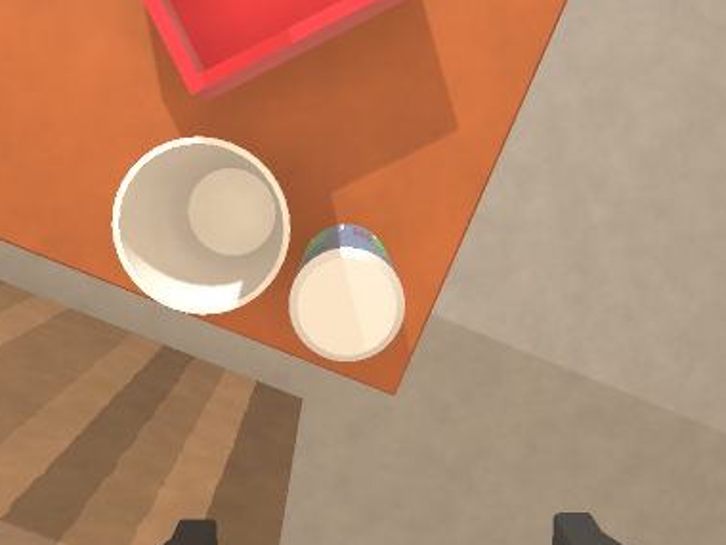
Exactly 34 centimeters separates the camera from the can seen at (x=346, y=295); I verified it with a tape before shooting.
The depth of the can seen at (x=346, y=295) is 34 centimeters.
